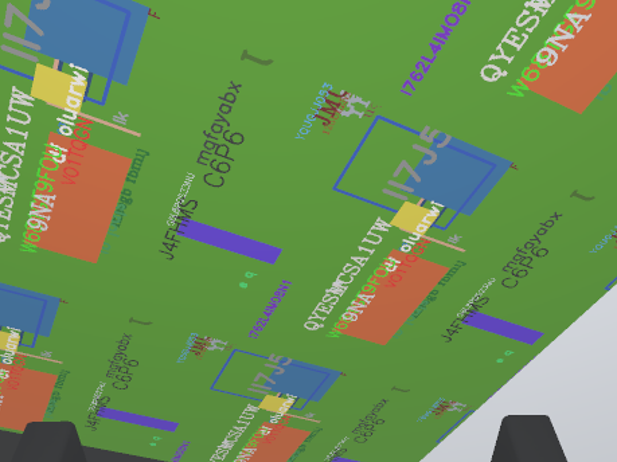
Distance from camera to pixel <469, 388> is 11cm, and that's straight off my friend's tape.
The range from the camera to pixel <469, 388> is 11cm.
